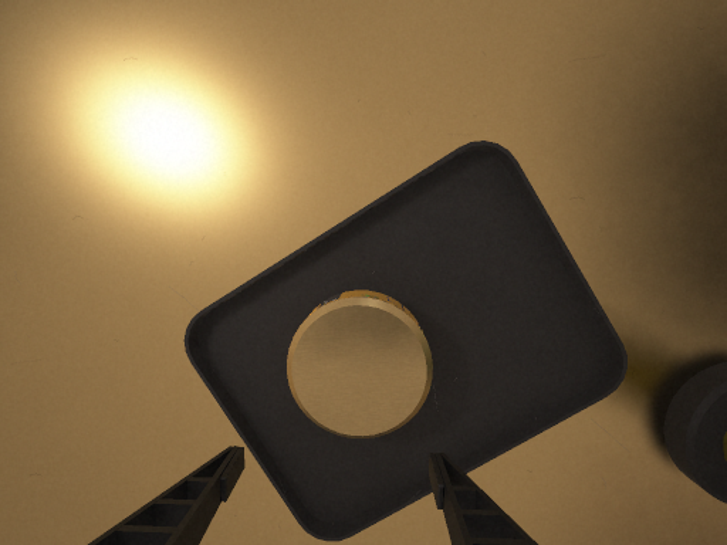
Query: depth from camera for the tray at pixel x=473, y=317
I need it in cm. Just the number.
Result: 23.7
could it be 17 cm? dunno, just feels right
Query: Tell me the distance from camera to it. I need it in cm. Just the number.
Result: 23.7
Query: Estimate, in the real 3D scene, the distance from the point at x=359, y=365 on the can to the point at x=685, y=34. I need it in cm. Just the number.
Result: 27.7
